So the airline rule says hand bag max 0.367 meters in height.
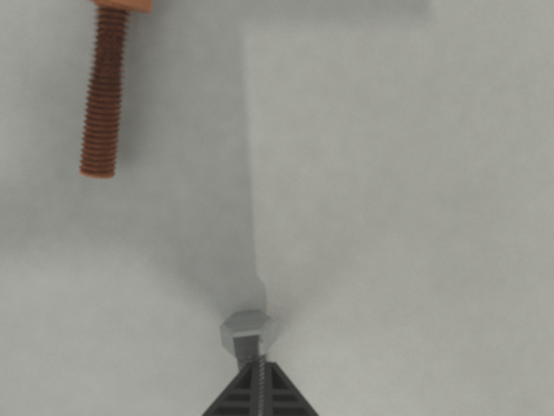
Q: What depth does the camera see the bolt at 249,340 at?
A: about 0.118 meters
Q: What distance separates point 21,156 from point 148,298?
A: about 0.047 meters
